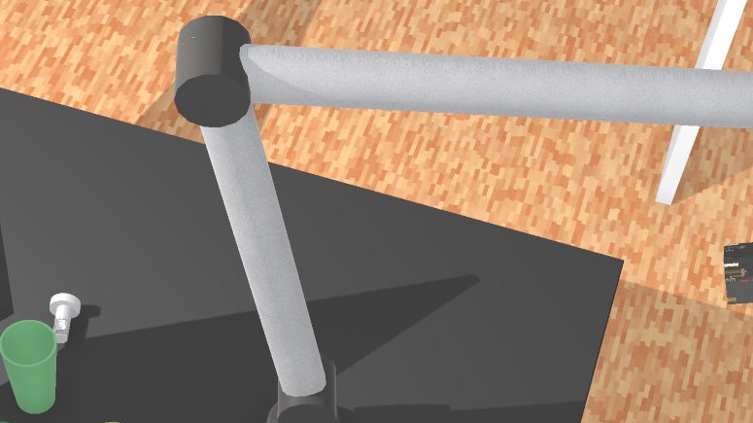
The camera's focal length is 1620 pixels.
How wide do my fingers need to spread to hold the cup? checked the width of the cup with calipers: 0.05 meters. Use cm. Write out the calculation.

Real span ≈ 5.0 cm (from the question)
Answer: 5.0 cm
